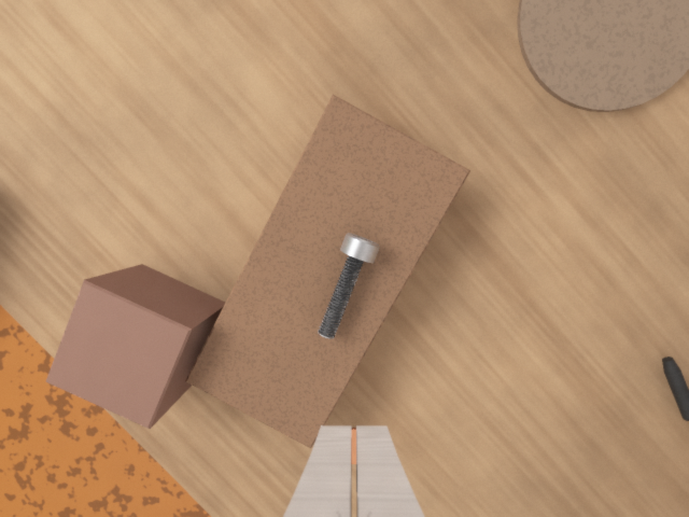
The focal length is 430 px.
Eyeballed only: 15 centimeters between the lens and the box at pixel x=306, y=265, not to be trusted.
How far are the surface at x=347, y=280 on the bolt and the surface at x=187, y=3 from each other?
roughly 15.7 centimeters

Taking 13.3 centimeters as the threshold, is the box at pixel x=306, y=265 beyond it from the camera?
yes

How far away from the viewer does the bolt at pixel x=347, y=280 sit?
roughly 17.9 centimeters

